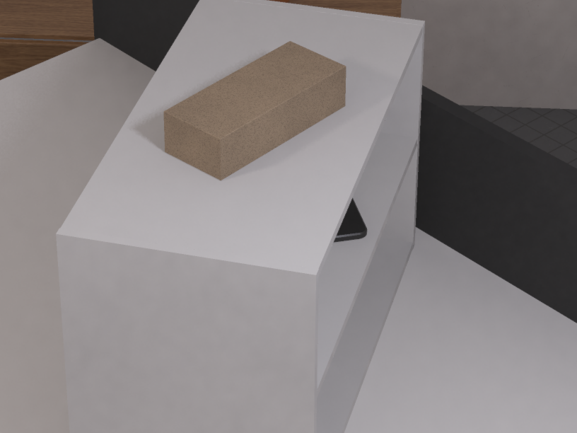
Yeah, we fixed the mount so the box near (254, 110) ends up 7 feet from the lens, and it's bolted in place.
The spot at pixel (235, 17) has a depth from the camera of 8 feet.
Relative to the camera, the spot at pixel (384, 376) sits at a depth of 8 feet.
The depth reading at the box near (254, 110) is 7 feet.
